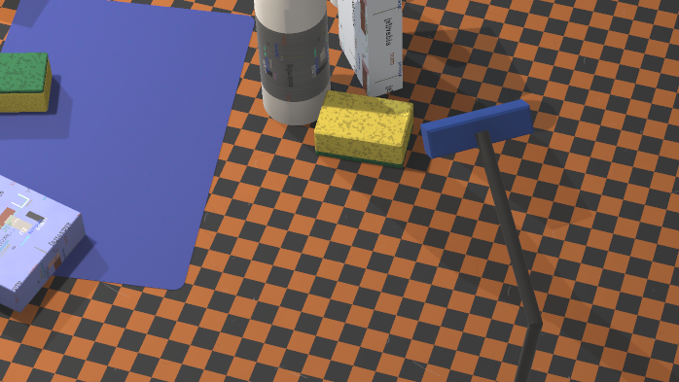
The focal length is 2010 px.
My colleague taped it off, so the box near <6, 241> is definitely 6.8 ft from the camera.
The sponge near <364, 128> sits 7.1 ft from the camera.
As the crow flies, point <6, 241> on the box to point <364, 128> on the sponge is 1.3 ft.
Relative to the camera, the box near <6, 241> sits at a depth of 6.8 ft.
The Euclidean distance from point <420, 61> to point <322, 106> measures 0.5 ft.
